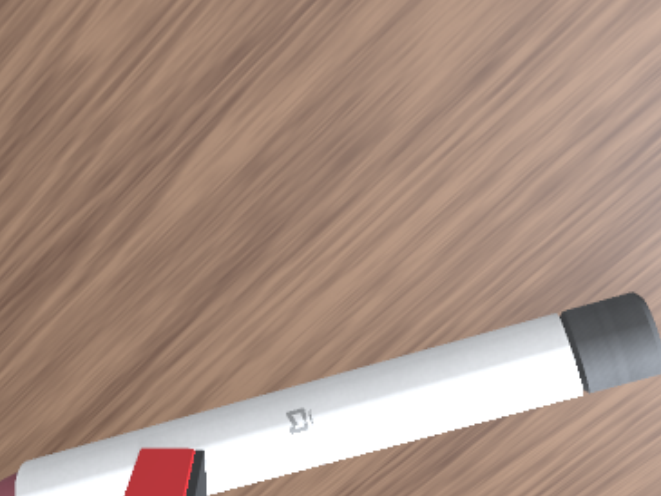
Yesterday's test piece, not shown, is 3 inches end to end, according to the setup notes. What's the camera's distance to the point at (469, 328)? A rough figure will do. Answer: ~6 inches
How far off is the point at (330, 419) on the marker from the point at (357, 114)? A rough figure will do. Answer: ~2 inches
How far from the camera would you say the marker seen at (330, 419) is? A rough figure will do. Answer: ~6 inches
